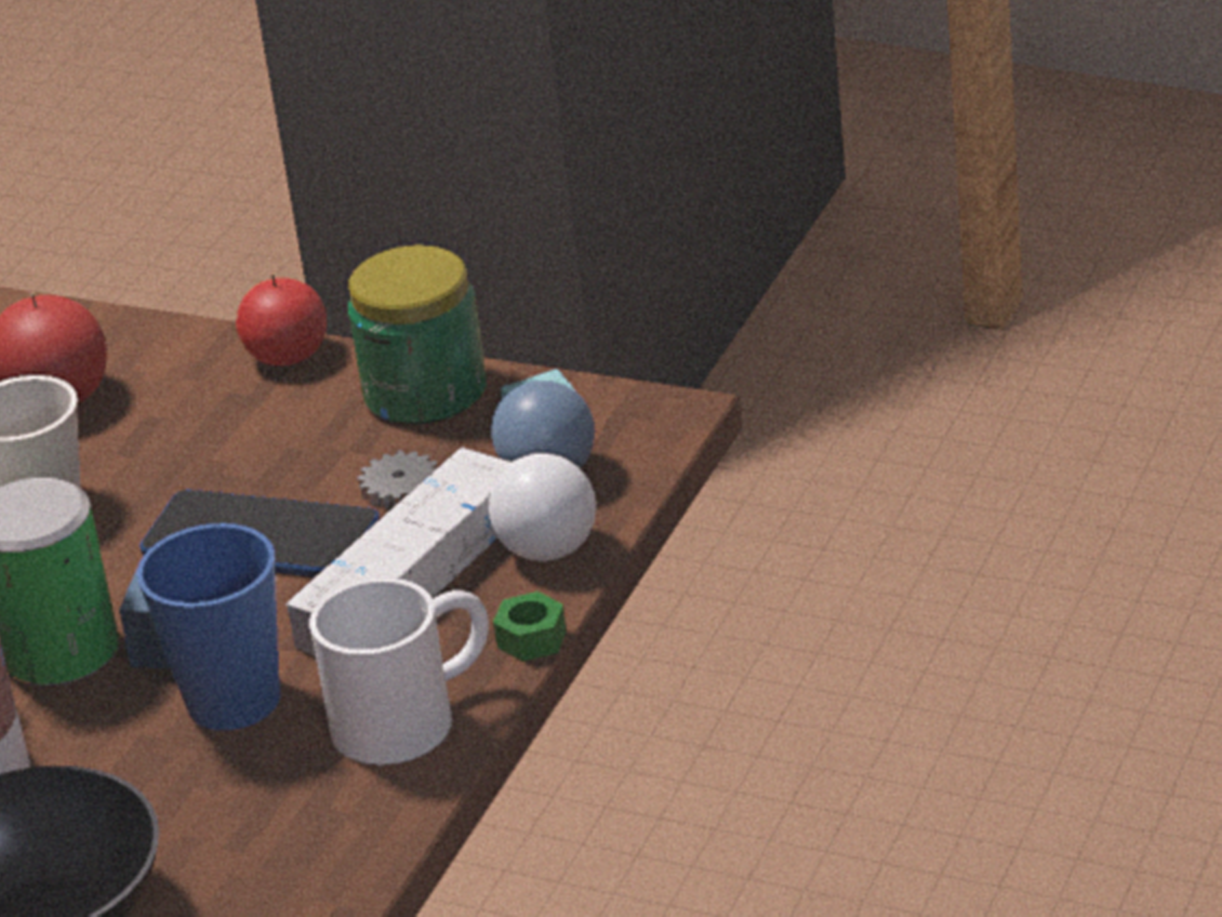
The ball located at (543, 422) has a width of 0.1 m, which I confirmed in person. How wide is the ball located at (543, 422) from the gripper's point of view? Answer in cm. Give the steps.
Real span ≈ 10.0 cm, as given
No estimate is needed, so the answer is 10.0 cm.
